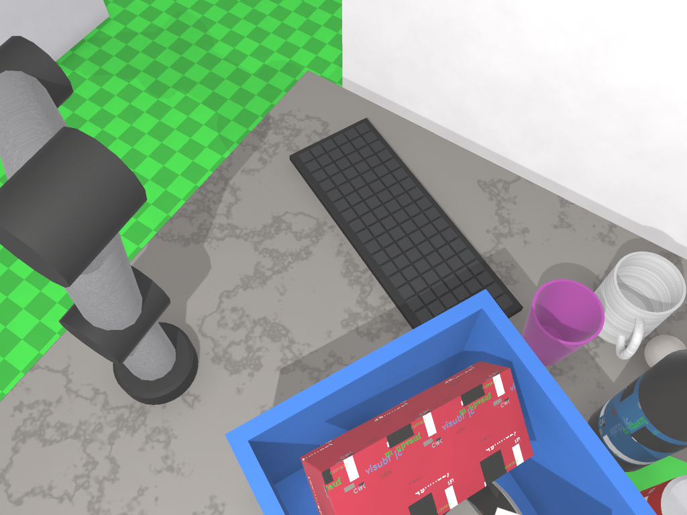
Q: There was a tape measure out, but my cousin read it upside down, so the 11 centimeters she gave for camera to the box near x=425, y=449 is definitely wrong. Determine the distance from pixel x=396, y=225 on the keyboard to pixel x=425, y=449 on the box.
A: approx 39.8 centimeters
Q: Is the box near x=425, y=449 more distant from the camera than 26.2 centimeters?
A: Yes.
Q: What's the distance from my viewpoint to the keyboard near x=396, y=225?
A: Roughly 85.7 centimeters.
